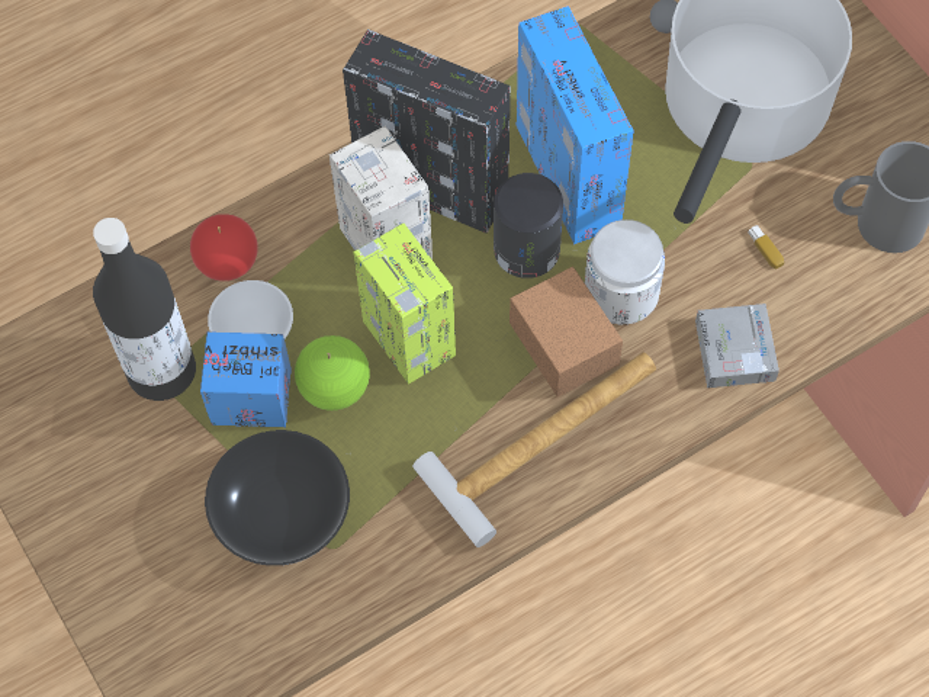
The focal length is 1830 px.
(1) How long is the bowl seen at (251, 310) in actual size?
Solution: 0.09 m.
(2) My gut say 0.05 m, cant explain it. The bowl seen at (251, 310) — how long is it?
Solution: 0.09 m.
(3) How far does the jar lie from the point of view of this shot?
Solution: 1.92 m.
